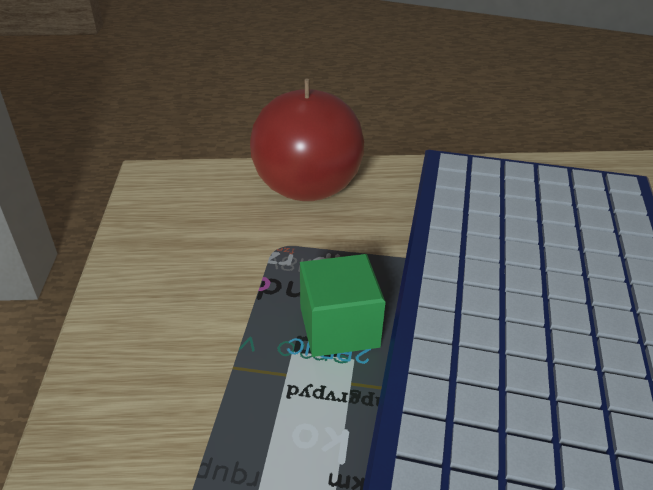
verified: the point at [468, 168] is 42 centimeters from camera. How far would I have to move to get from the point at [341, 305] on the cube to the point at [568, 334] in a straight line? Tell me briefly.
Straight line: 11.2 centimeters.
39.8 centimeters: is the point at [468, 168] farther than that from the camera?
Yep
